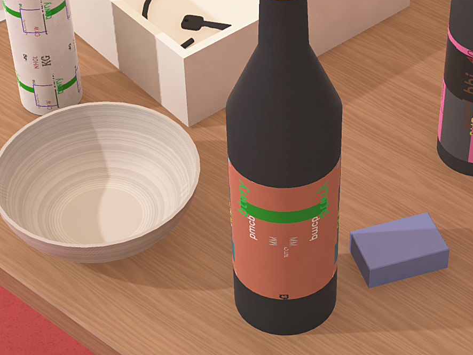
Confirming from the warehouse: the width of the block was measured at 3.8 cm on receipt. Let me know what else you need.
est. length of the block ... 5.7 cm
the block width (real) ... 3.8 cm
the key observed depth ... 102.1 cm
